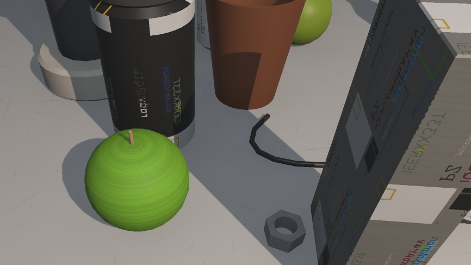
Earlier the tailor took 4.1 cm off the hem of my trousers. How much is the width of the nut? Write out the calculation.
Distance from the camera ~ 27.9 cm
Edges: (264, 224), (304, 237)
Apparent size = sqrt((304 - 264)**2 + (237 - 224)**2) = 42 px
Focal length ~ 390 px
True size = distance from the camera * apparent size / focal length = 27.9 * 42 / 390 = 3.0 cm
